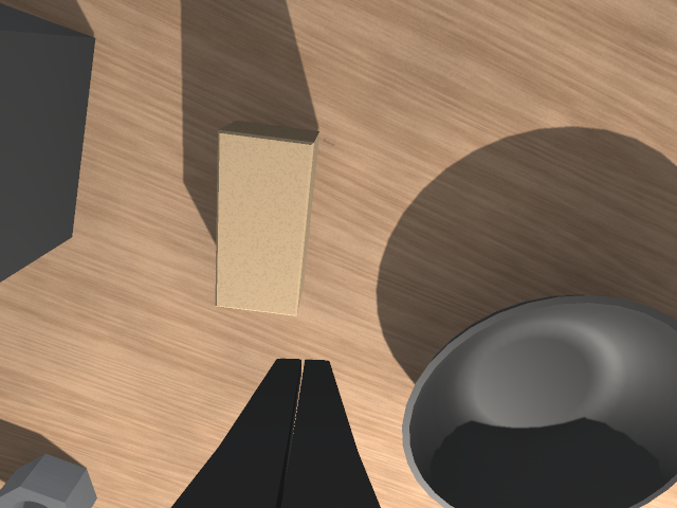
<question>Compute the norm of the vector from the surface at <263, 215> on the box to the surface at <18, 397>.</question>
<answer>about 0.172 m</answer>
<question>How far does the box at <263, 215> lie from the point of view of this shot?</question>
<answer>about 0.155 m</answer>
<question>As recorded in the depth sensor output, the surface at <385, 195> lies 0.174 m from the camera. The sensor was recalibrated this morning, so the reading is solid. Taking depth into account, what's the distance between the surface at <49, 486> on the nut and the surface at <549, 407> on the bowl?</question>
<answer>about 0.243 m</answer>
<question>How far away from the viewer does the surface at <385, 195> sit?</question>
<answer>0.174 m</answer>
